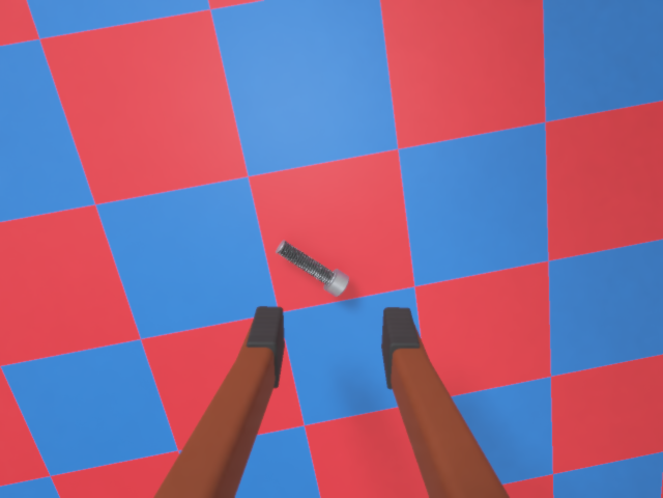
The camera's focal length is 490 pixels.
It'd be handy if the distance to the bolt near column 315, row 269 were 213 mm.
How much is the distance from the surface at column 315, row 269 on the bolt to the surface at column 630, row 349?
Around 143 mm
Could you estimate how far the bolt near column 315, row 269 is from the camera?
Around 182 mm
